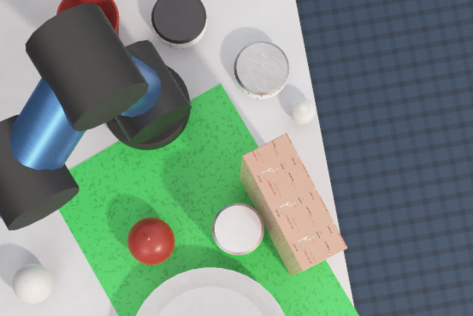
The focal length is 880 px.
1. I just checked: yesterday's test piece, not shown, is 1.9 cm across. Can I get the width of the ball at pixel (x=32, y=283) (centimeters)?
5.8 centimetres
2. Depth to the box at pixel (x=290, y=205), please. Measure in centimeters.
114.1 centimetres
